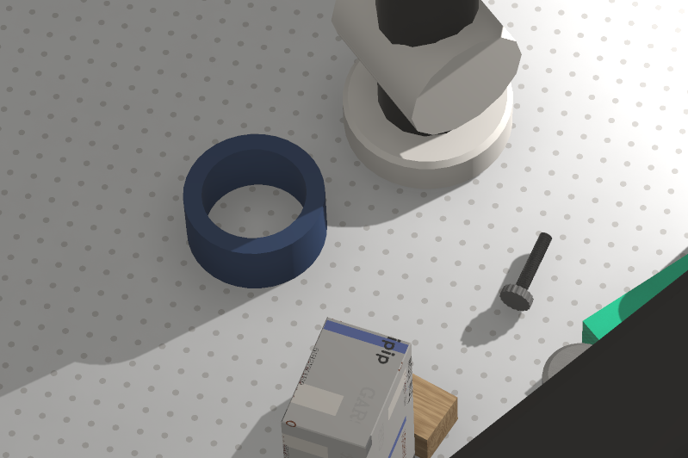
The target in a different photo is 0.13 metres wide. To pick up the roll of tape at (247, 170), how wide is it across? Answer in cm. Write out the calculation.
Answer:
Depth ≈ 328.1 cm
Endpoints: (185, 215), (325, 206)
Apparent span = √((325 − 185)² + (215 − 206)²) = 140 px
Focal length ≈ 4550 px
Physical span = depth × apparent span ÷ focal length = 328.1 × 140 ÷ 4550 = 10.1 cm
